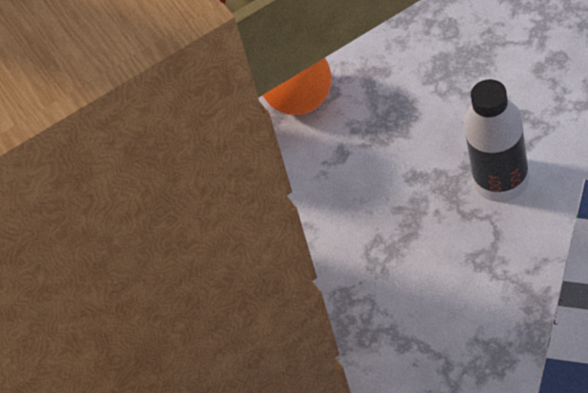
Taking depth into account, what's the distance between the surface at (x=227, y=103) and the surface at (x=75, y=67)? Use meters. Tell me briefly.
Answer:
Straight-line distance, the surface at (x=227, y=103) to the surface at (x=75, y=67): 0.1m.
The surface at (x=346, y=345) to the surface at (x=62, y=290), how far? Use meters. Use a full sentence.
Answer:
Measured point to point, the surface at (x=346, y=345) and the surface at (x=62, y=290) are 0.48m apart.
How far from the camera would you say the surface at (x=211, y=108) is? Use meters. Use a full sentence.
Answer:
The surface at (x=211, y=108) is at a depth of 1.31m.
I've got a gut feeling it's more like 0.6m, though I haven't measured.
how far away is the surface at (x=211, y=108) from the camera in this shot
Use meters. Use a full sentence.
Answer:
Measured from the camera, the surface at (x=211, y=108) is 1.31m away.
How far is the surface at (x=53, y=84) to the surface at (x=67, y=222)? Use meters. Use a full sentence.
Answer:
A string stretched from the surface at (x=53, y=84) to the surface at (x=67, y=222) would measure 0.1m.
